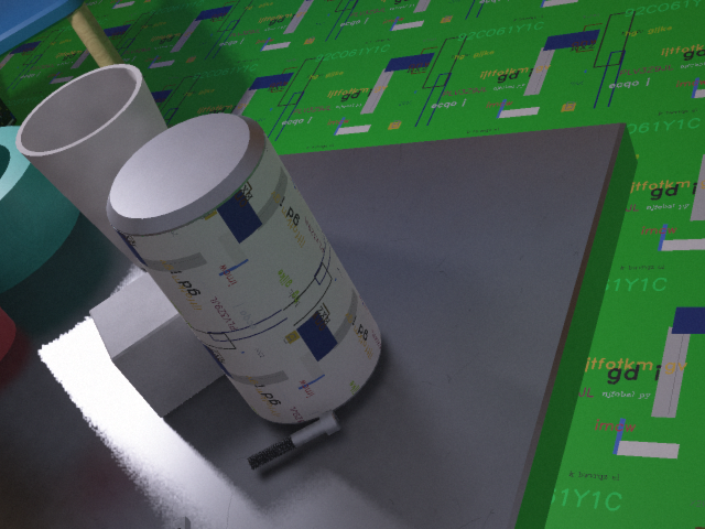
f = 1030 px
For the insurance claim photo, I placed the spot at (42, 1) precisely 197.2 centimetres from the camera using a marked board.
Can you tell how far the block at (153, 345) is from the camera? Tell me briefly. Depth: 54.2 centimetres.
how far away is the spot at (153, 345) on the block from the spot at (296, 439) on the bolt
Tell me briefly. It comes to 9.6 centimetres.
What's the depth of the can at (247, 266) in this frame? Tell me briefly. It's 44.9 centimetres away.
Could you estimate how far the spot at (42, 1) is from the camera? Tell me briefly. The camera is 197.2 centimetres from the spot at (42, 1).
